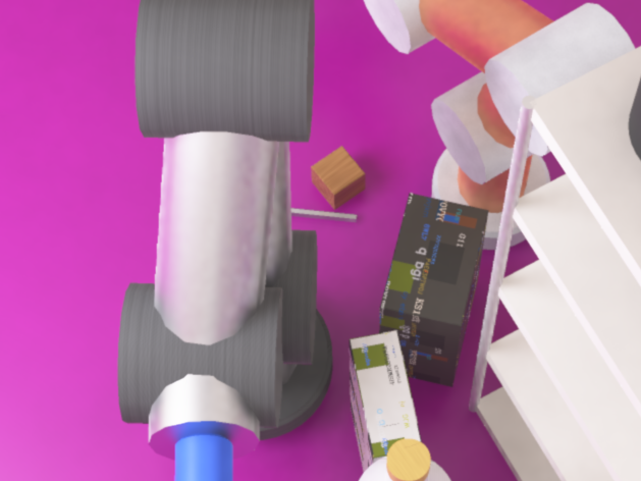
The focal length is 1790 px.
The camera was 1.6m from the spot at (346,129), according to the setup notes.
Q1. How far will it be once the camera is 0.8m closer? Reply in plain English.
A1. It works out to 0.8m.

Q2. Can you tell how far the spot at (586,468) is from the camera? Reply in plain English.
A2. 1.32m from the camera.

